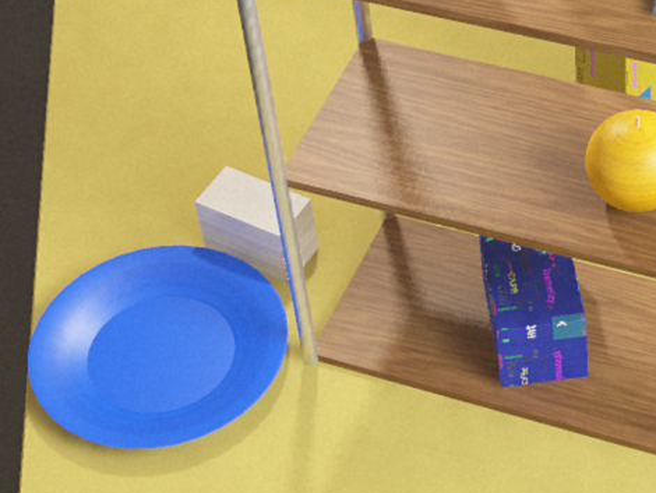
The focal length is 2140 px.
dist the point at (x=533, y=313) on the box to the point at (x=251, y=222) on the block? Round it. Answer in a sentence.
Measured in 3D, the distance from the point at (x=533, y=313) on the box to the point at (x=251, y=222) on the block is 0.3 m.
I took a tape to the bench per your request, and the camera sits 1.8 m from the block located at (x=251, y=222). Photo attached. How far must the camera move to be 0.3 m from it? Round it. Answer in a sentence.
Going by the figure you gave, it's 1.5 m.
